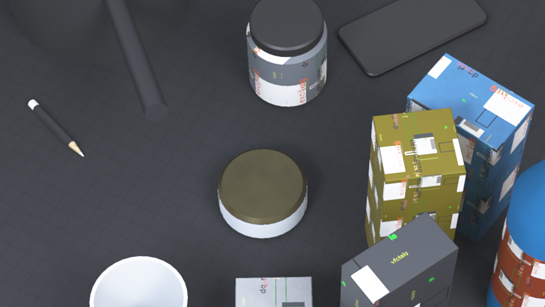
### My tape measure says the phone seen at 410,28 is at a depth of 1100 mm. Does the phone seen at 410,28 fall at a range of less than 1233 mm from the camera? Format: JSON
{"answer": true}

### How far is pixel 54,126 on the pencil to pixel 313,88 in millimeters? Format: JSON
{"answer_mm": 209}

